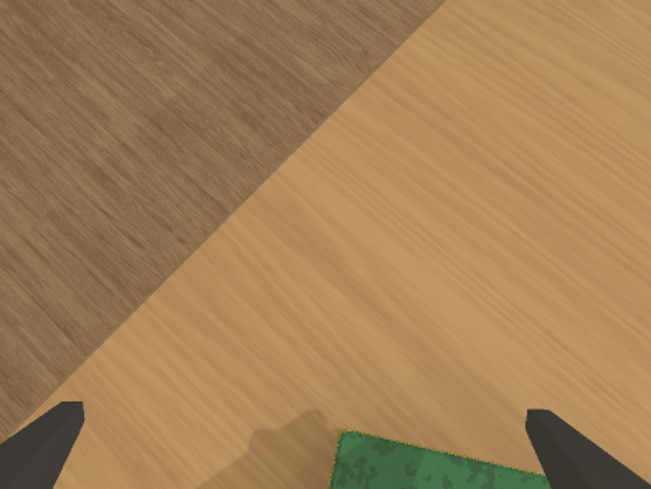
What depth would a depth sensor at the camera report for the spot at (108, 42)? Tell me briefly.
The depth is 50.2 in.
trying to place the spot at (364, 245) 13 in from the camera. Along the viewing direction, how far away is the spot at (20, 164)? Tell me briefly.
The depth is 47.3 in.
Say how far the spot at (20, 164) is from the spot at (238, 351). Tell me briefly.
Looks like 45.6 in.
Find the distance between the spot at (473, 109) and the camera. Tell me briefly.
It's 9.6 in away.
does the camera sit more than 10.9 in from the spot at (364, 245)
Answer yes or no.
no
